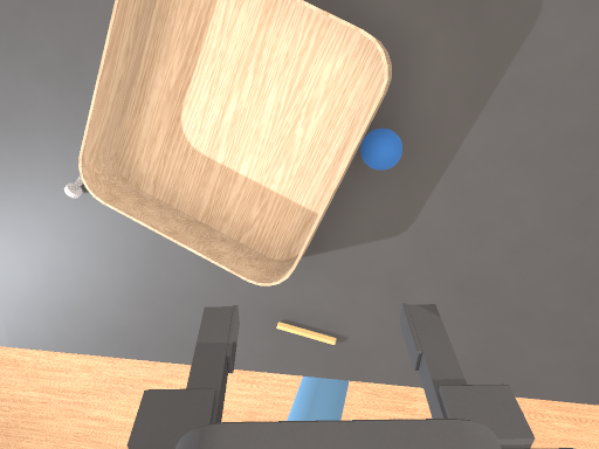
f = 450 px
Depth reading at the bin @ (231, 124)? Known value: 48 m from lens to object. About 47.6 cm, going by the photo. Is 48 m a typo?
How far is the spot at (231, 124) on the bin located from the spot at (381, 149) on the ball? 16.6 cm
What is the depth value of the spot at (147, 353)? 61.6 cm
